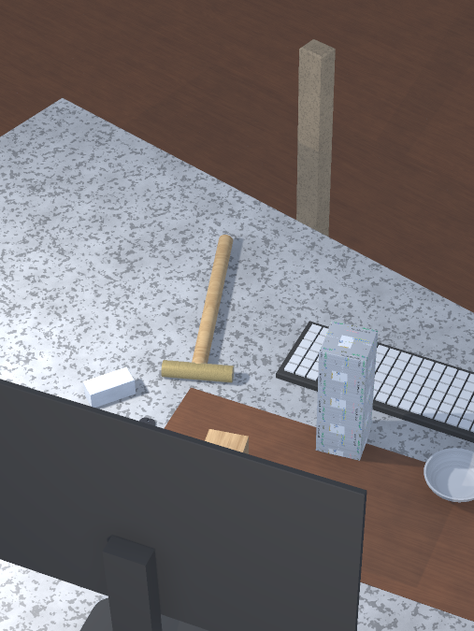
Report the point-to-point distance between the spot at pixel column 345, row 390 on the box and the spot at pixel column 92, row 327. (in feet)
1.6 feet

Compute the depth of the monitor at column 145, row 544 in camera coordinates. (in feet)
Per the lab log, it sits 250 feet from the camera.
About 5.5 feet, going by the photo. Is 250 feet a typo?

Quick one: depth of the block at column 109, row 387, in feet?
7.3 feet

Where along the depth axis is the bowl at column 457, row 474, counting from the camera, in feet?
6.9 feet

